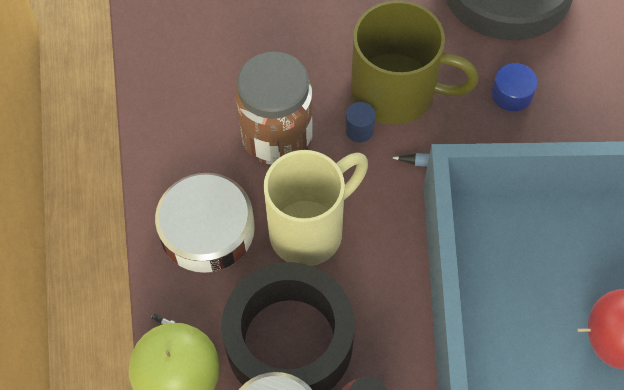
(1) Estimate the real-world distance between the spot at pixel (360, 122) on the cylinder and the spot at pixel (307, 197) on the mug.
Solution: 8.6 cm.
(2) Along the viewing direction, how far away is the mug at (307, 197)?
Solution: 88.2 cm.
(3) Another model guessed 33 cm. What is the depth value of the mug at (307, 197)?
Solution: 88.2 cm.
